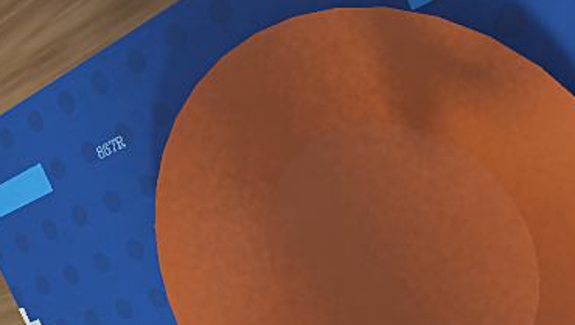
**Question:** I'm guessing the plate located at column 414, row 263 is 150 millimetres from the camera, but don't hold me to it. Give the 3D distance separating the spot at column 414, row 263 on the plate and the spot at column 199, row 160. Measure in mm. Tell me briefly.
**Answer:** ~80 millimetres

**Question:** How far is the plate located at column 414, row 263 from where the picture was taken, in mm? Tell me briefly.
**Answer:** About 220 millimetres.

